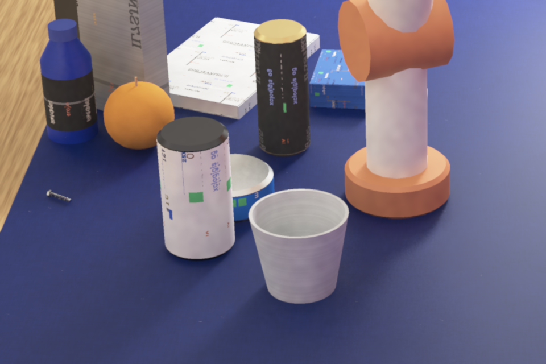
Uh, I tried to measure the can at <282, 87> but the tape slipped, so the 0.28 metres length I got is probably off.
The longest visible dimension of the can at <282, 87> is 0.14 metres.
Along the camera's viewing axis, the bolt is 1.89 metres out.
